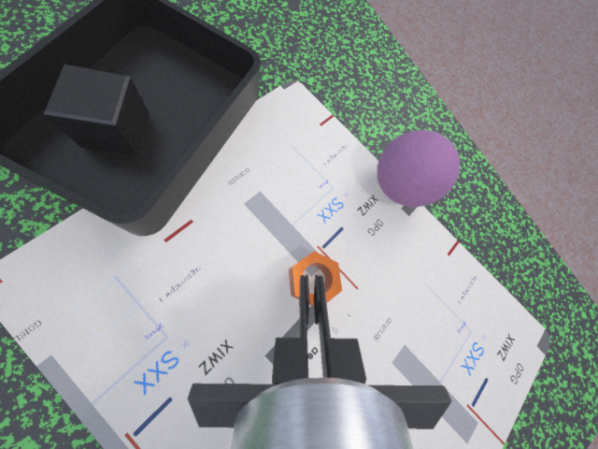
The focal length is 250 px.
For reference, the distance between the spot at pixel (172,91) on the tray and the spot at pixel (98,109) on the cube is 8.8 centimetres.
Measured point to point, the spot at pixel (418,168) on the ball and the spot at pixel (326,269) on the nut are 11.9 centimetres apart.
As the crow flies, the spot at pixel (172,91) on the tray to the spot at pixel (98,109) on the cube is 8.8 centimetres.
